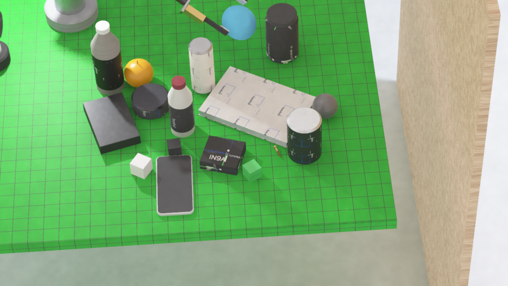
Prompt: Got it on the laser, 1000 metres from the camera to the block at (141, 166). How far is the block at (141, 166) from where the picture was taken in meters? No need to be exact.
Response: I think there's been a mix-up: it looks like 3.4 metres, not 1000 metres.

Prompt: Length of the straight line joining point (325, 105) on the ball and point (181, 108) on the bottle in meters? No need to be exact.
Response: About 0.3 metres, straight-line.

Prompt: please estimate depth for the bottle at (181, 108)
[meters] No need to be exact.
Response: It's about 3.4 metres away.

